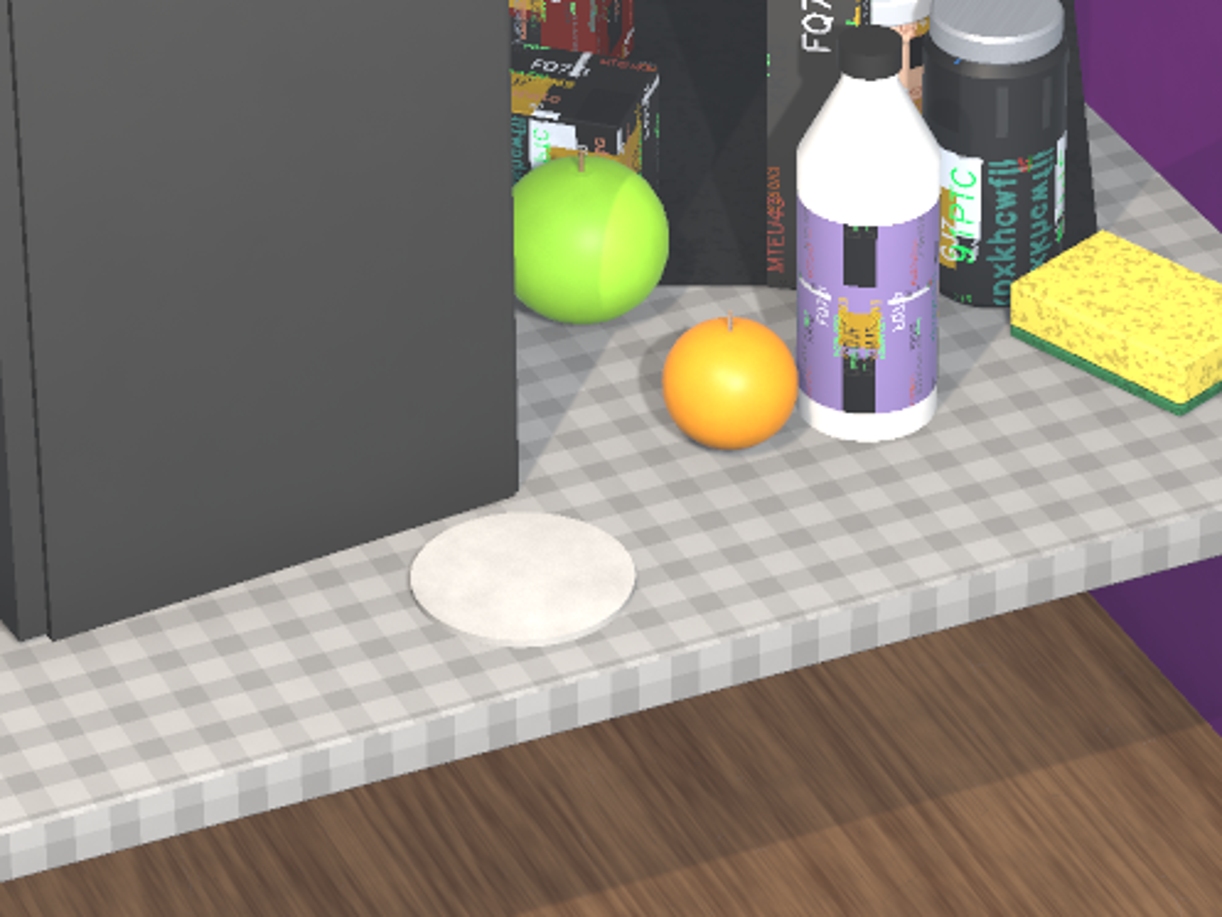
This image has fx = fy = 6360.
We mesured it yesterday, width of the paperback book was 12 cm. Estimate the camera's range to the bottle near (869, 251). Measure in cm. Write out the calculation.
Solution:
Actual size ≈ 6.5 cm
Opposite edges: (797, 232), (938, 232)
Size in the image = 938 − 797 = 141 px
Distance = focal length × actual size ÷ size in the image = 6360 × 6.5 ÷ 141 = 293.2 cm
